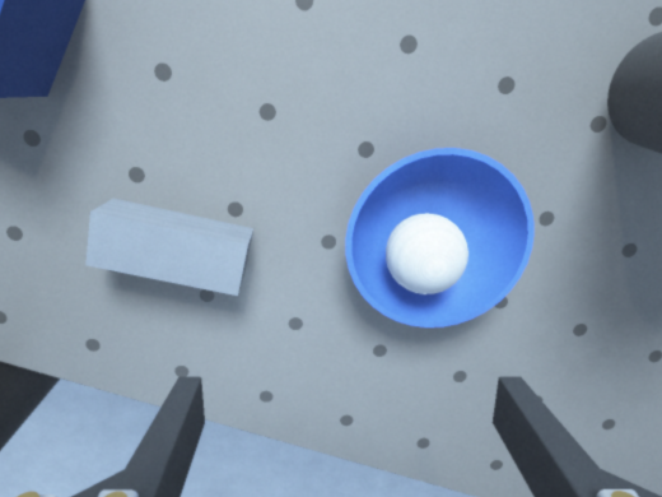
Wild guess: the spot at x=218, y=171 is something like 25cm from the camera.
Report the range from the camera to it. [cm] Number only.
23
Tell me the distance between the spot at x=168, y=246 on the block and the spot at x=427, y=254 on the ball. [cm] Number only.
12
